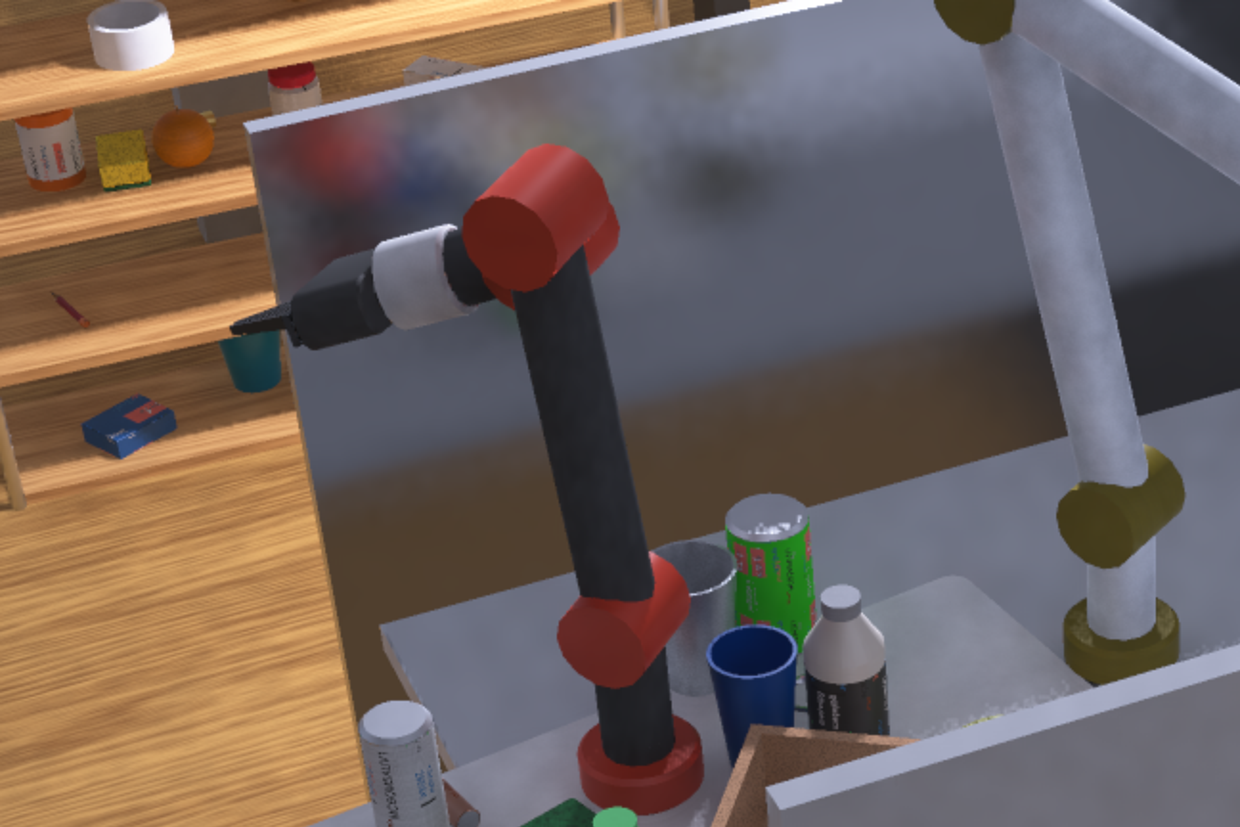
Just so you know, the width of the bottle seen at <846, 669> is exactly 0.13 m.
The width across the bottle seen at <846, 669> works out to 0.13 m.
